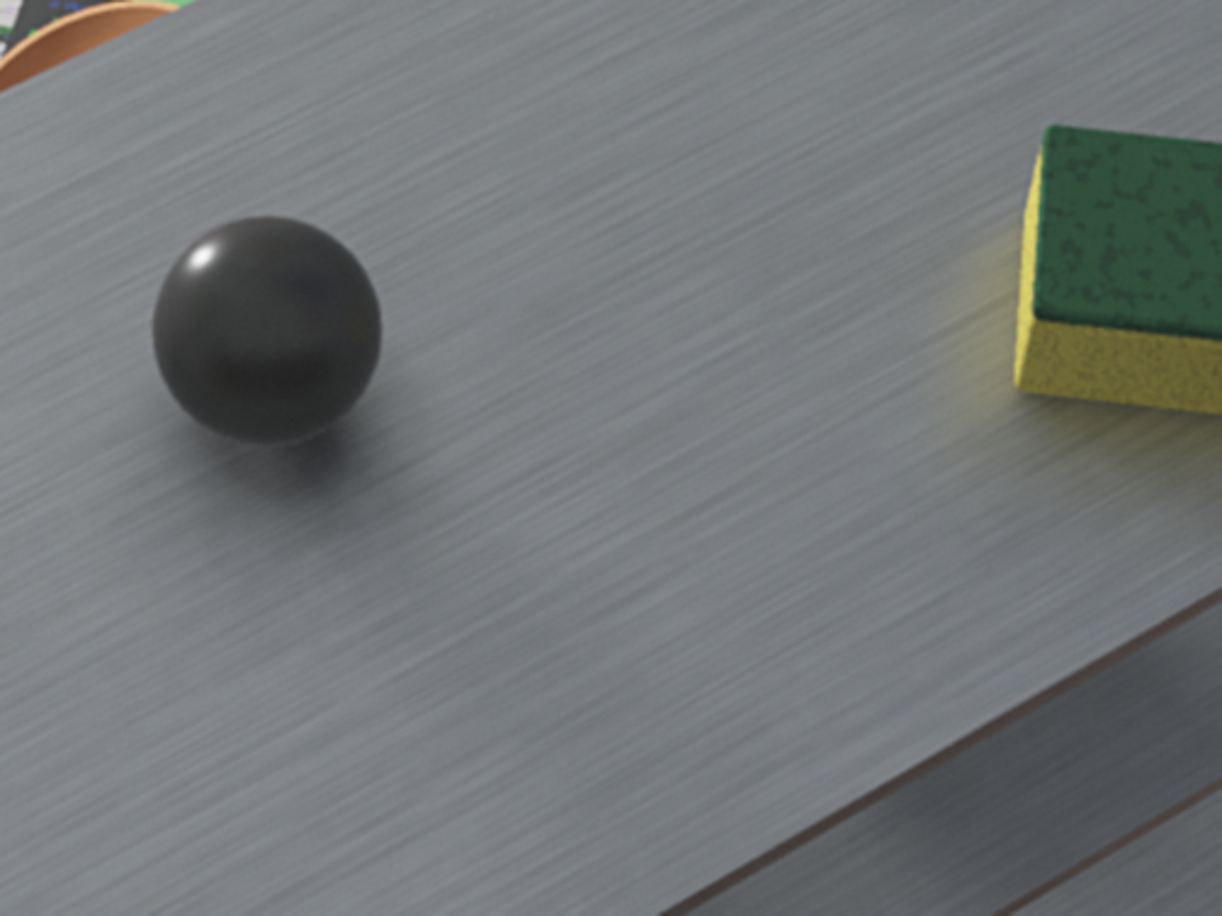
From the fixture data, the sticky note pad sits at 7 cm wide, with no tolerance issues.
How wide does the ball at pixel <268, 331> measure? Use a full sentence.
The width across the ball at pixel <268, 331> works out to 5.5 cm.
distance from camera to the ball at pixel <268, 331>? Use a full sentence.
Along the camera's viewing axis, the ball at pixel <268, 331> is 93.3 cm out.
